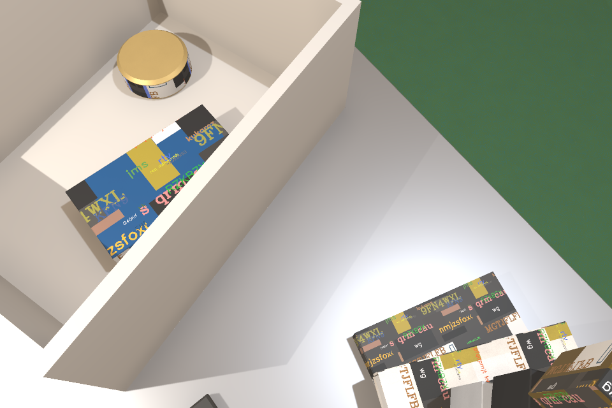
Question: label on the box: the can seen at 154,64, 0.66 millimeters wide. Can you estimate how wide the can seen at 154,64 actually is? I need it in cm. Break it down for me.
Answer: 0.66 millimeters can't be right, so I'll go by the picture.
Depth ≈ 59.2 cm
Edges: (123, 79), (186, 48)
Size in pixels = √((186 − 123)² + (79 − 48)²) = 70 px
Focal length ≈ 490 px
Physical size = depth × size in pixels ÷ focal length = 59.2 × 70 ÷ 490 = 8.5 cm
